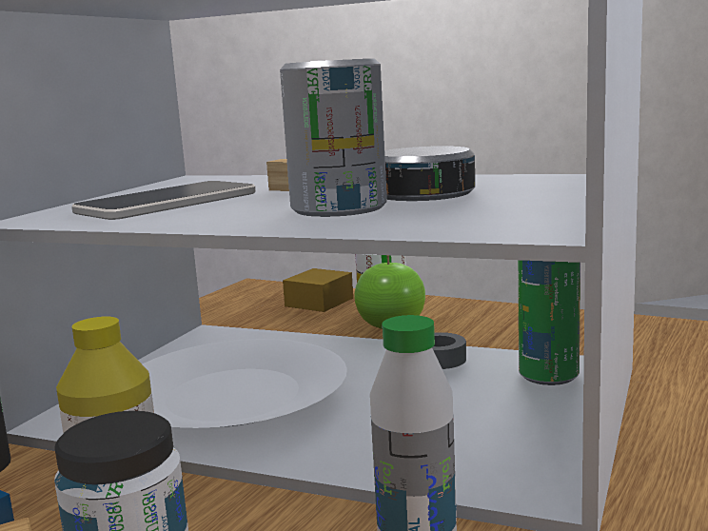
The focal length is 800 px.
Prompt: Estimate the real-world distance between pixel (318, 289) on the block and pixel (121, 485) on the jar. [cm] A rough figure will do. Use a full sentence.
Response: Measured in 3D, the distance from pixel (318, 289) on the block to pixel (121, 485) on the jar is 59 cm.

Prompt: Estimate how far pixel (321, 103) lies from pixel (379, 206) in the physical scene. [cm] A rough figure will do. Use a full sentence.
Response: From pixel (379, 206) to pixel (321, 103) it is 9 cm.

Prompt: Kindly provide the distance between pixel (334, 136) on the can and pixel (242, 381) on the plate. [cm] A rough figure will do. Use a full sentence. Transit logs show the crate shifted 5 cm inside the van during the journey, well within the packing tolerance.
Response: Measured point to point, pixel (334, 136) on the can and pixel (242, 381) on the plate are 28 cm apart.

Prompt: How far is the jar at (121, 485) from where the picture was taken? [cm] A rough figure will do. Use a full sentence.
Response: The jar at (121, 485) is at a depth of 40 cm.

